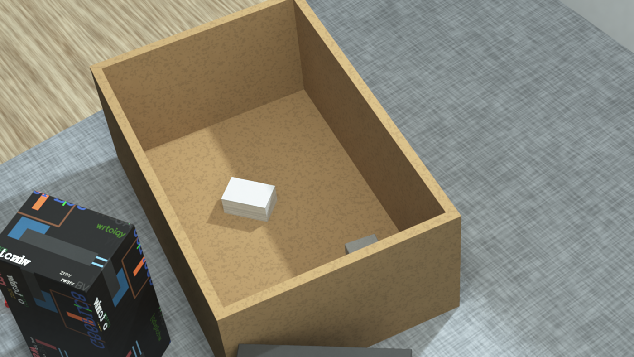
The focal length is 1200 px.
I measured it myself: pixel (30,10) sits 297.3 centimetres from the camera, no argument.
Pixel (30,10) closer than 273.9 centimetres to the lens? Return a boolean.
False
